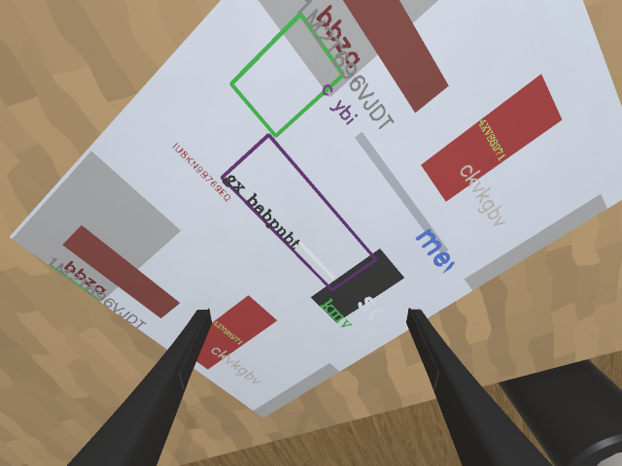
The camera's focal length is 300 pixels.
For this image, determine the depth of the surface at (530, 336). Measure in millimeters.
216 mm
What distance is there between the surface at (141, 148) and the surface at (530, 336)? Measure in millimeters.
275 mm
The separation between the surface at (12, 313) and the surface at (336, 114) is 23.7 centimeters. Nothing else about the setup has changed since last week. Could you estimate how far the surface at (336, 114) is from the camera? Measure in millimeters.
152 mm
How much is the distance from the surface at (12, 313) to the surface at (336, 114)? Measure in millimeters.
237 mm
